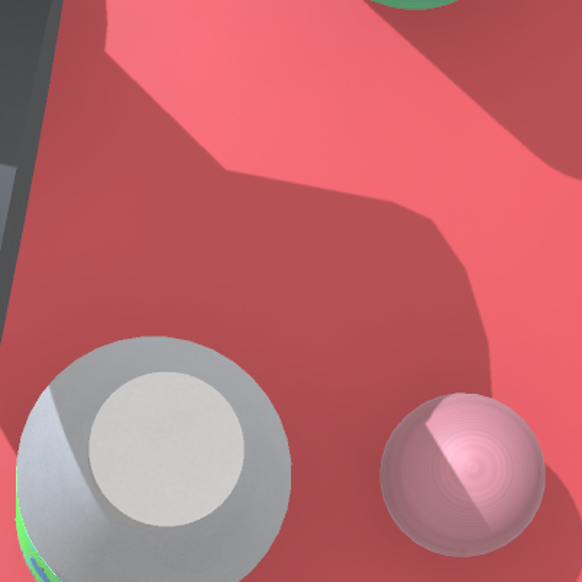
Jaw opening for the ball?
3.9 cm

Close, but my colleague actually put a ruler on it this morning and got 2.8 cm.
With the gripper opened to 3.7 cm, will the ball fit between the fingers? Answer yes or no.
yes

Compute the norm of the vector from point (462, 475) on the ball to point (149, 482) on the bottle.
11.9 cm

